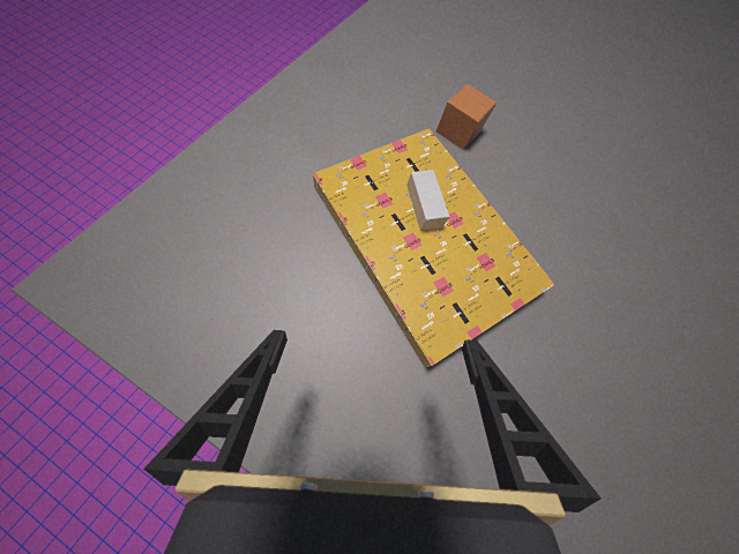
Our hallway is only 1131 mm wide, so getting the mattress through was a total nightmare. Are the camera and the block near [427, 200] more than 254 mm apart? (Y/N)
Y.

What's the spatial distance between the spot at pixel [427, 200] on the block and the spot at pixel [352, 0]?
Close to 1970 mm.

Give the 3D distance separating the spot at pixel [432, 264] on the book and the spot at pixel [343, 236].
Roughly 109 mm.

